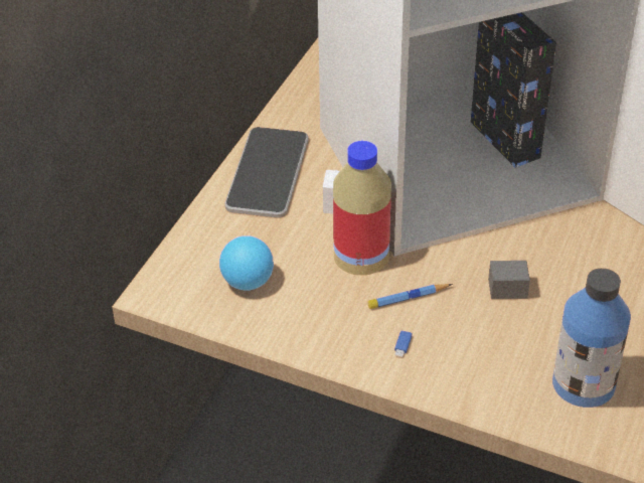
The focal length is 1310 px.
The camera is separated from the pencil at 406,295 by 1.36 m.
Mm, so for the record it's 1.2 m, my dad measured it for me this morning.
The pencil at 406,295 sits 1.2 m from the camera.
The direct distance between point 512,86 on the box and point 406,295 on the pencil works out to 0.24 m.
